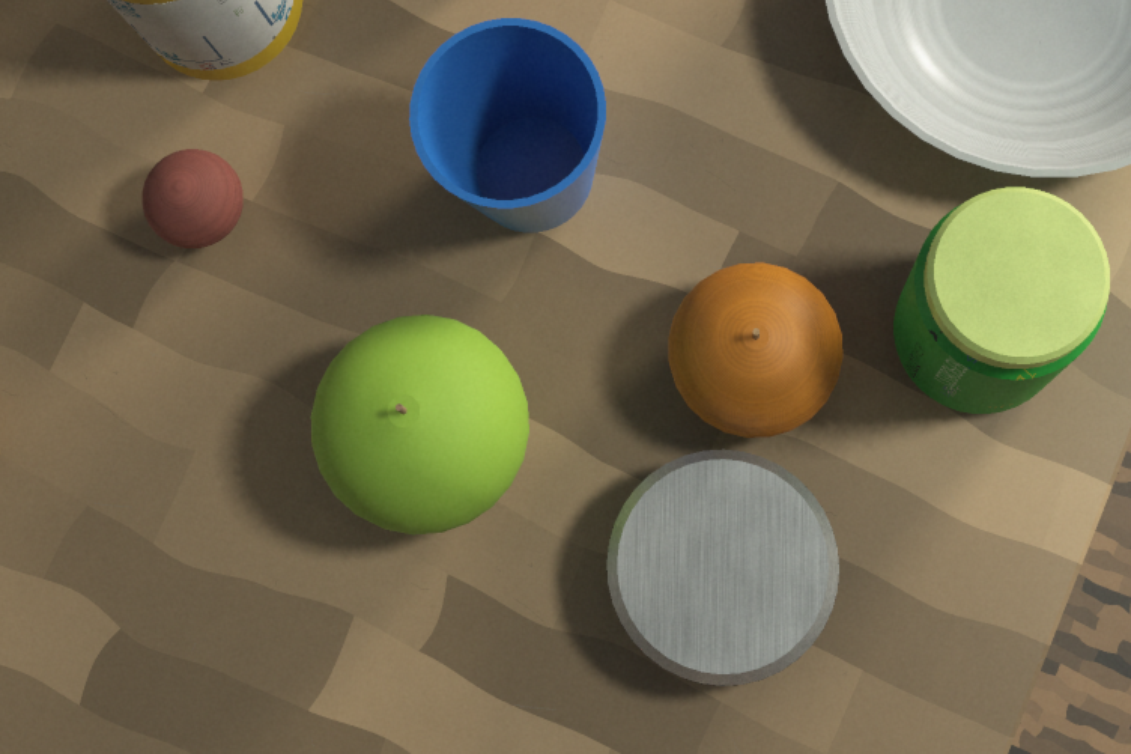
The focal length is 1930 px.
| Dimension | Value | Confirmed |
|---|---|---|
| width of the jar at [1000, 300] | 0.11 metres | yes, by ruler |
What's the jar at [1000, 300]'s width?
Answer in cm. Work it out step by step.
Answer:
Physical size ≈ 11.0 cm (given)
There's nothing to calculate: the width is 11.0 cm.
